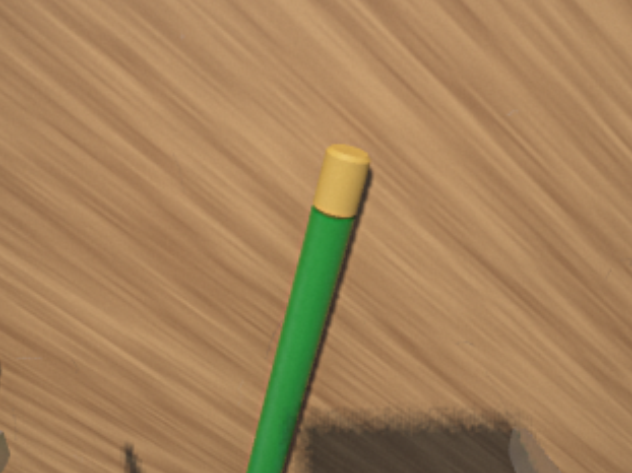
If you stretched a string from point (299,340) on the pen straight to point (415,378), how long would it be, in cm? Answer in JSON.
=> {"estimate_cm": 3.8}
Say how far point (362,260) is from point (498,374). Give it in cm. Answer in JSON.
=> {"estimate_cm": 5.1}
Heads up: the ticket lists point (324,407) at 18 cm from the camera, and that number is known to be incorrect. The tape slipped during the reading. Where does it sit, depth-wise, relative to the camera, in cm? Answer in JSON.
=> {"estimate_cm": 16.6}
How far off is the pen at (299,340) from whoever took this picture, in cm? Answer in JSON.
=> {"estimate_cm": 14.5}
